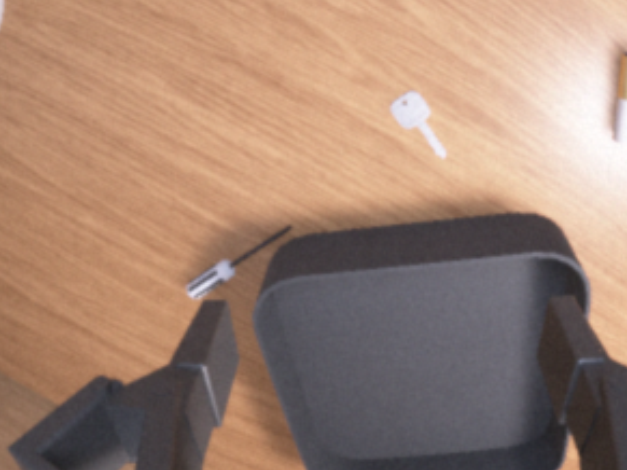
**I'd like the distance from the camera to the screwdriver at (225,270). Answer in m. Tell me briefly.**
Close to 0.436 meters.

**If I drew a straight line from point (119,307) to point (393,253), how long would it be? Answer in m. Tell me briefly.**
roughly 0.273 meters

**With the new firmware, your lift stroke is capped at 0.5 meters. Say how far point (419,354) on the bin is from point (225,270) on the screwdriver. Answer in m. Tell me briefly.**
About 0.188 meters apart.

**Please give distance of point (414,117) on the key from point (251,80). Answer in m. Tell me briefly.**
About 0.117 meters.

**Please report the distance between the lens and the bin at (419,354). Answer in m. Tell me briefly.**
Approximately 0.474 meters.

